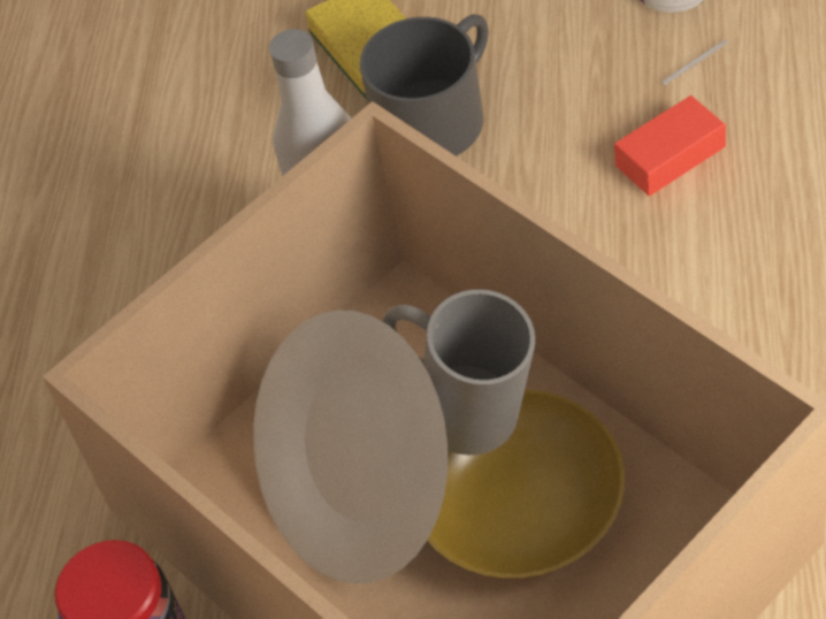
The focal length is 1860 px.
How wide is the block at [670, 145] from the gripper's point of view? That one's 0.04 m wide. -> The block at [670, 145] has a width of 0.04 m.
